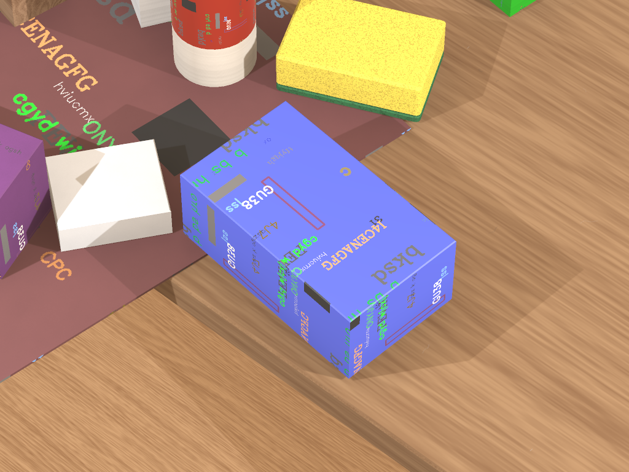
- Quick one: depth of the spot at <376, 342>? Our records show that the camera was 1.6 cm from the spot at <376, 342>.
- Roughly 1.6 m. The 1.6 cm figure must have the wrong number or unit.
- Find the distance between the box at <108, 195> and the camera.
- 1.67 m.
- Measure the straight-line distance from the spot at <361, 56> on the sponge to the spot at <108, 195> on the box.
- 0.21 m.
